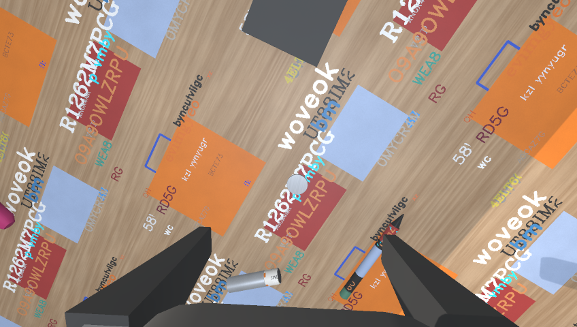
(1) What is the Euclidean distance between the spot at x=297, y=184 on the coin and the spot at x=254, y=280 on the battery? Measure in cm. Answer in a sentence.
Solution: From the spot at x=297, y=184 on the coin to the spot at x=254, y=280 on the battery it is 9.8 cm.
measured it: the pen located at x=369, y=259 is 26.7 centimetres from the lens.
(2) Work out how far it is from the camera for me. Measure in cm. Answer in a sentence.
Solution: The camera sees the pen located at x=369, y=259 at a depth of 26.7 cm.
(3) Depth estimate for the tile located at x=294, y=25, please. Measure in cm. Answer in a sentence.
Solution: The tile located at x=294, y=25 is at a depth of 22.8 cm.
